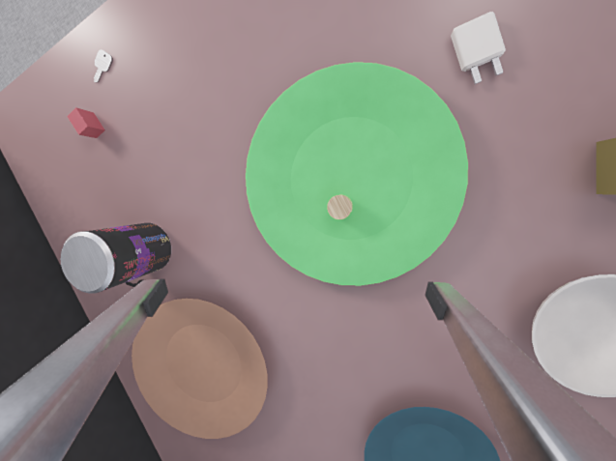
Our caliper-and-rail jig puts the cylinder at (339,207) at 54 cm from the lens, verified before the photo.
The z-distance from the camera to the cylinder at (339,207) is 54 cm.
